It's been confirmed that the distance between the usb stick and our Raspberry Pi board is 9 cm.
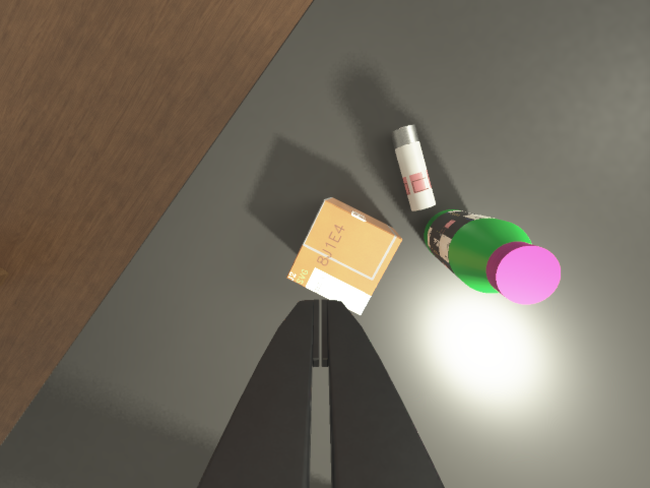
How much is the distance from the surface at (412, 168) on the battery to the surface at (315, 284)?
13 cm
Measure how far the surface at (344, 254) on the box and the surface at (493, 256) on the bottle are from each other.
10 cm
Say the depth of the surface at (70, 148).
132 cm
